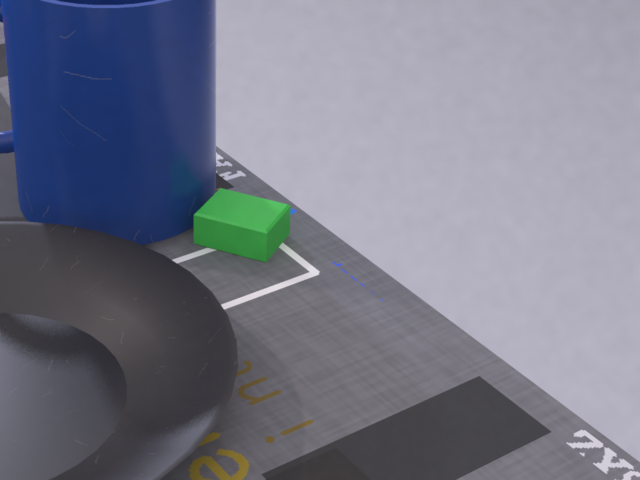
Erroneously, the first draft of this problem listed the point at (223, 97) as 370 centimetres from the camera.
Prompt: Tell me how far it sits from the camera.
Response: About 259.2 centimetres

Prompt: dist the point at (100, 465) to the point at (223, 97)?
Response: About 216.3 centimetres

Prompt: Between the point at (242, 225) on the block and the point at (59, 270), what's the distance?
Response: About 8.1 centimetres

